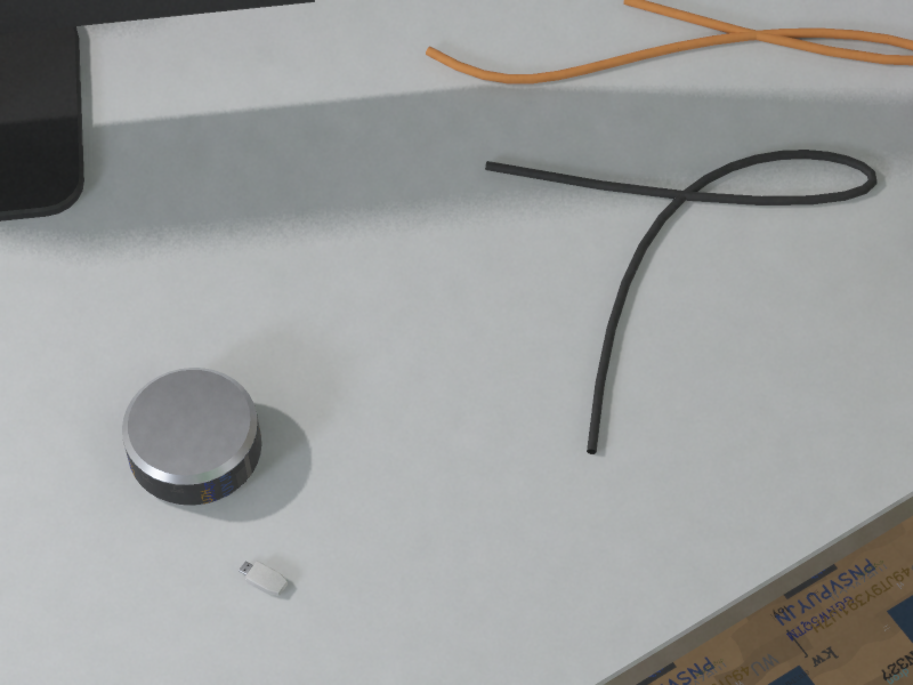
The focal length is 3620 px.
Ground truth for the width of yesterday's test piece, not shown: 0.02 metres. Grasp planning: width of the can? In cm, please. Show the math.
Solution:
Distance from the camera ≈ 225.3 cm
Edges: (127, 452), (256, 420)
Apparent span = √((256 - 127)² + (452 - 420)²) = 133 px
True span = distance from the camera × apparent span / focal length = 225.3 × 133 / 3620 = 8.3 cm
